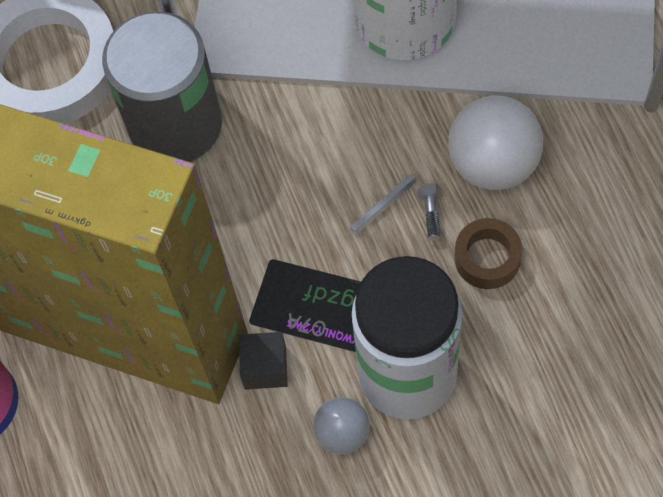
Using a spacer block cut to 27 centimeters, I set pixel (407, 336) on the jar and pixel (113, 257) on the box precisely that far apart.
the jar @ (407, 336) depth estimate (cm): 122
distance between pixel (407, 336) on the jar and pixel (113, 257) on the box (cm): 27
